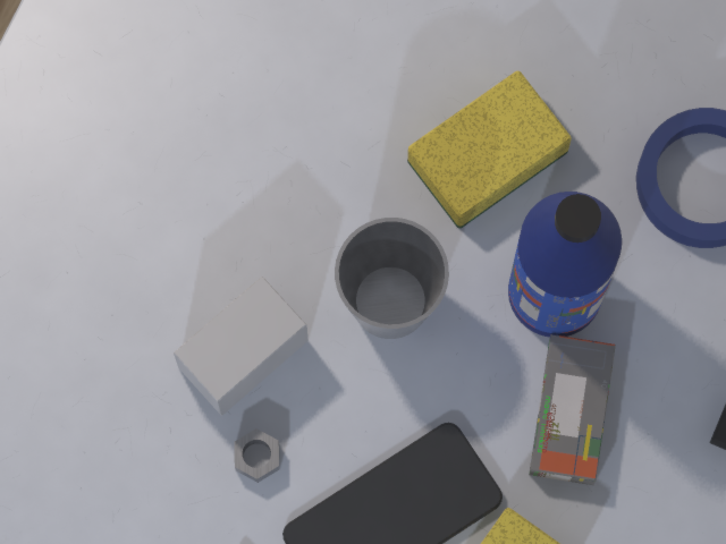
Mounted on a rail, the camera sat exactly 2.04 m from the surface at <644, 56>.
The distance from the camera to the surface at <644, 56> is 2.04 m.
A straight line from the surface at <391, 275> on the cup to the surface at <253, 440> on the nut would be 0.16 m long.
